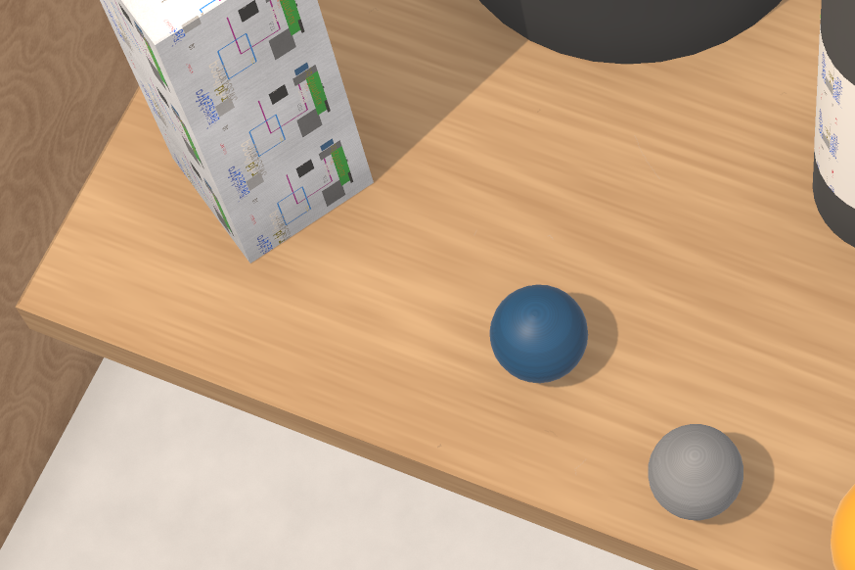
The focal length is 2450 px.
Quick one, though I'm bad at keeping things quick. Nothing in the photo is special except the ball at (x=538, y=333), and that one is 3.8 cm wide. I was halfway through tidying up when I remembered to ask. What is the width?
3.8 cm
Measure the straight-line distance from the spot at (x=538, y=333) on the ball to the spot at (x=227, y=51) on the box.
roughly 16.7 cm
